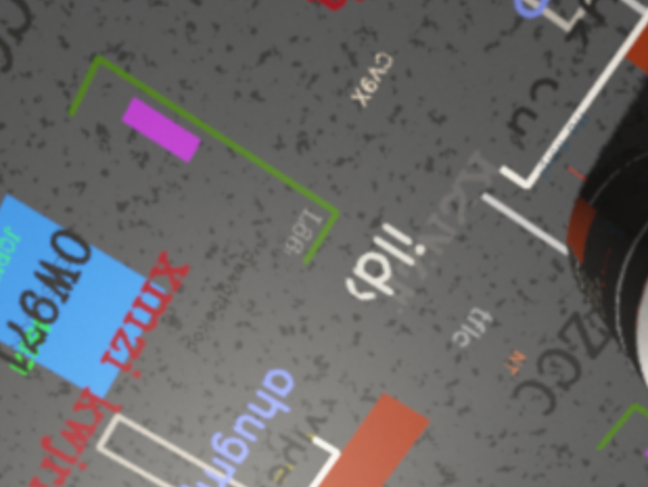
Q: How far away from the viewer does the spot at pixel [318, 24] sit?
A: 0.262 meters.
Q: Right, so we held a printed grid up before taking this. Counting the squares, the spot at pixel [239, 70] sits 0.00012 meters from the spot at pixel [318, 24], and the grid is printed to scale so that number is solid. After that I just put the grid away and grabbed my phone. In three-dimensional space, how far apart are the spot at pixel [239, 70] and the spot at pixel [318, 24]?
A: 0.00012 meters can't be right. It looks like about 0.035 meters.
